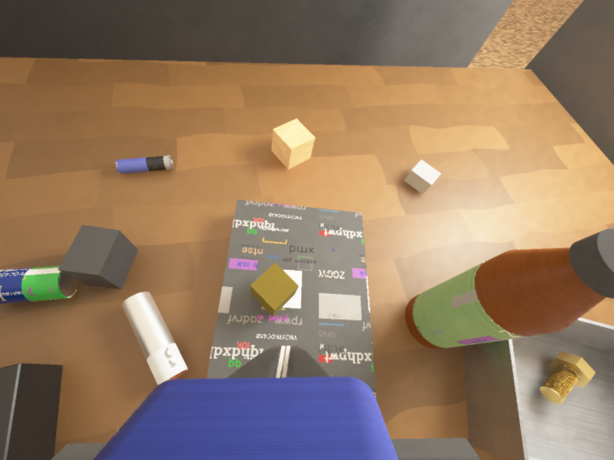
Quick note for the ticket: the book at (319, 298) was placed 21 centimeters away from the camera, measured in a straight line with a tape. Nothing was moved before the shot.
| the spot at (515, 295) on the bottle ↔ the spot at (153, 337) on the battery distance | 21.4 centimeters. |
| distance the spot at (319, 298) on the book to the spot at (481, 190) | 24.2 centimeters. |
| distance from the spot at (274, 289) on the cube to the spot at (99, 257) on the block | 11.9 centimeters. |
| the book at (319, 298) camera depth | 21 centimeters. |
